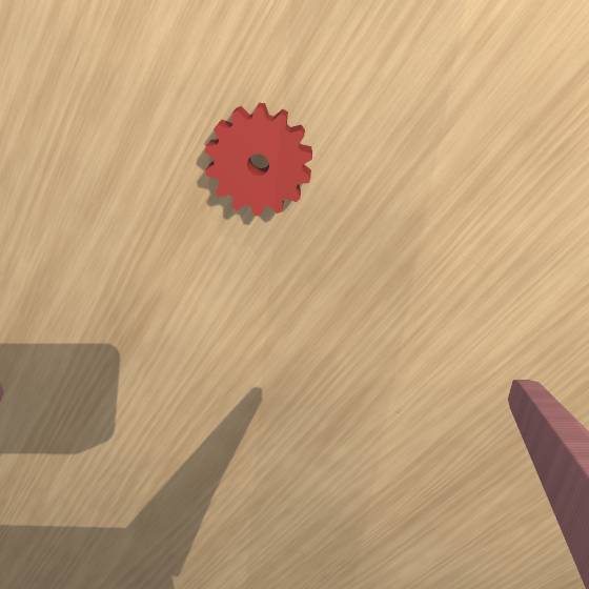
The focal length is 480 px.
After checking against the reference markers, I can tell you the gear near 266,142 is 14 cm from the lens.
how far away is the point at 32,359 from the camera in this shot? 19.5 cm
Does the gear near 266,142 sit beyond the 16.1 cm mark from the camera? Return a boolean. false
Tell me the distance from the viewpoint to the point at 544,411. 6.5 cm
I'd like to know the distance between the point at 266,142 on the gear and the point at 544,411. 10.4 cm
